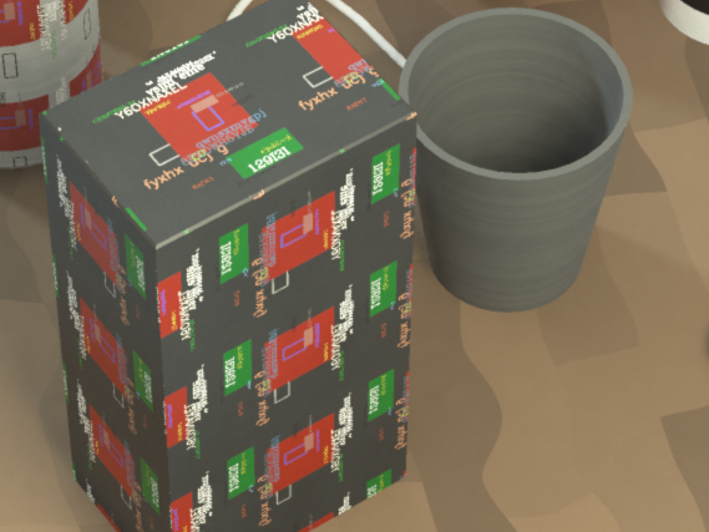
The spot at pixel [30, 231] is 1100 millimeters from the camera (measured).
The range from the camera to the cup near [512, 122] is 1087 millimeters.
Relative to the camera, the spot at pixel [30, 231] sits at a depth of 1100 millimeters.
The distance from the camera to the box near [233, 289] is 912 millimeters.
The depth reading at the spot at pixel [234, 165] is 896 millimeters.
